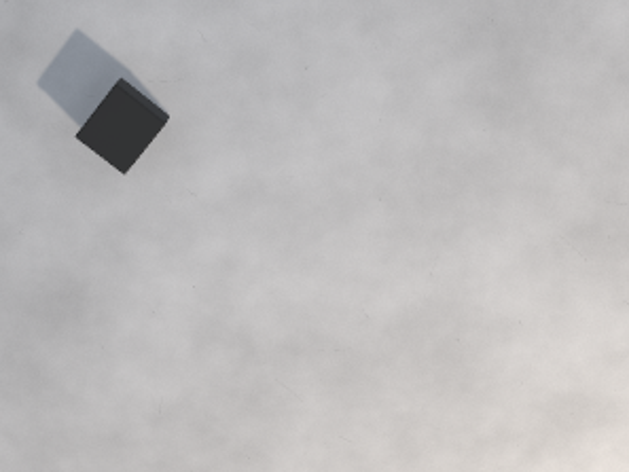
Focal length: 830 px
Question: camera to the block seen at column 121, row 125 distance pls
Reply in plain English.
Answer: The range from the camera to the block seen at column 121, row 125 is 0.381 m.

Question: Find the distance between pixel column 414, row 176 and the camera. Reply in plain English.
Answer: The z-distance from the camera to pixel column 414, row 176 is 0.417 m.

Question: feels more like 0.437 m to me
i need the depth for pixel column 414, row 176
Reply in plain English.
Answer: Along the camera's viewing axis, pixel column 414, row 176 is 0.417 m out.

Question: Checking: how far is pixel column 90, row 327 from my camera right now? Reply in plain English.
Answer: Measured from the camera, pixel column 90, row 327 is 0.434 m away.

